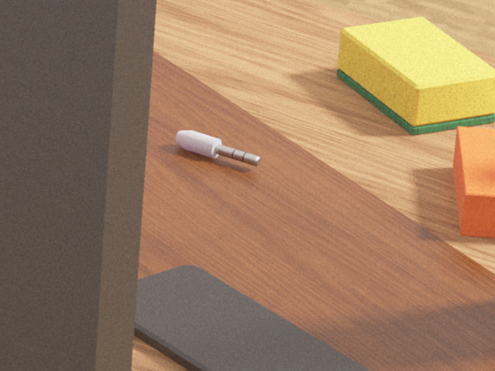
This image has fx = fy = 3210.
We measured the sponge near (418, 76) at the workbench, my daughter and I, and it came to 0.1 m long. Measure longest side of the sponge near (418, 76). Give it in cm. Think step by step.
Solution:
Physical size = 10.0 cm (as stated)
No estimate is needed, so the answer is 10.0 cm.
